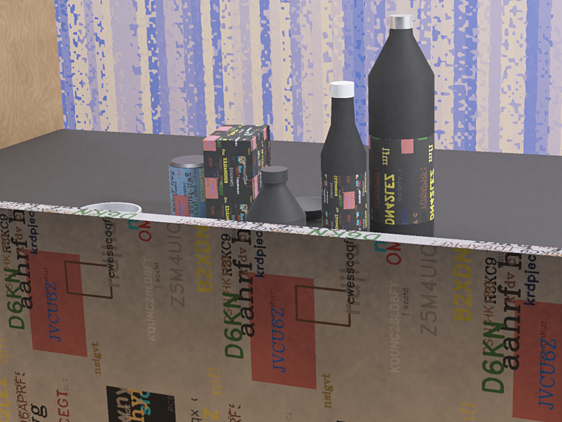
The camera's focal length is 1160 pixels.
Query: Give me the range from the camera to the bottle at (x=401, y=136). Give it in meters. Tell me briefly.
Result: The bottle at (x=401, y=136) has a depth from the camera of 1.512 m.
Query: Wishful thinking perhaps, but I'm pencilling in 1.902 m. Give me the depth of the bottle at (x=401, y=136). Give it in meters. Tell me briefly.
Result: The camera sees the bottle at (x=401, y=136) at a depth of 1.512 m.
